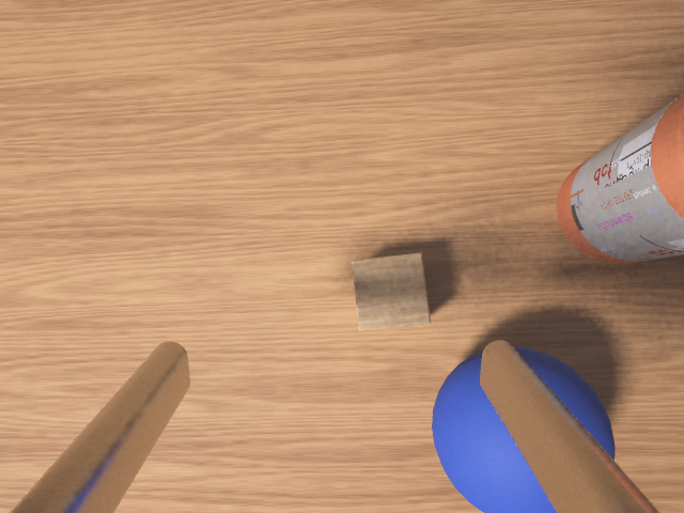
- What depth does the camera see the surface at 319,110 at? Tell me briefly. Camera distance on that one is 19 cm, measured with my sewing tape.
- 19 cm, as you mentioned.
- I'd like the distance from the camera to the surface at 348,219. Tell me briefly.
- 18.3 cm.
